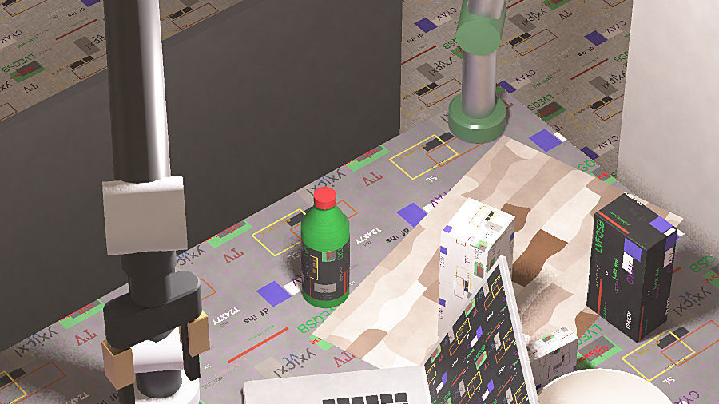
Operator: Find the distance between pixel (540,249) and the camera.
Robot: Roughly 3.83 m from the viewpoint.
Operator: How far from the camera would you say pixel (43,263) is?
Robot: About 4.01 m from the camera.
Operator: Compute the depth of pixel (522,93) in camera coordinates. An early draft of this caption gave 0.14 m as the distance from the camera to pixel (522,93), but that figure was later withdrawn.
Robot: 5.12 m.
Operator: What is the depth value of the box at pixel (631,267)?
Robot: It's about 3.62 m away.
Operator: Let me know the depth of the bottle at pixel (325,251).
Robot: It's 3.67 m away.
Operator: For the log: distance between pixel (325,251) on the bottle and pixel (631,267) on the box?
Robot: They're about 0.41 m apart.
